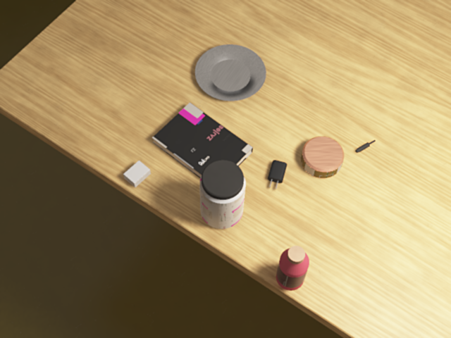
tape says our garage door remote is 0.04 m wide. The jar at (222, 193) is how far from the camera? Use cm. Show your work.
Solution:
Real span ≈ 8.0 cm
Endpoints: (200, 194), (244, 194)
Apparent span = 244 − 200 = 44 px
Focal length ≈ 700 px
Distance from the camera = focal length × real span / apparent span = 700 × 8.0 / 44 = 127.3 cm
